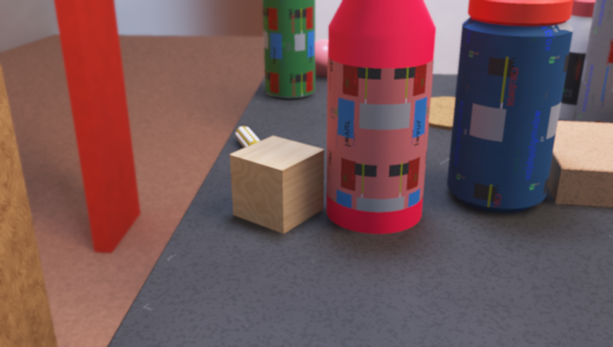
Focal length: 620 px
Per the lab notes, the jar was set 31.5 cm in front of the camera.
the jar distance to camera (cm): 31.5
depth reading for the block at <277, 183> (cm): 31.4
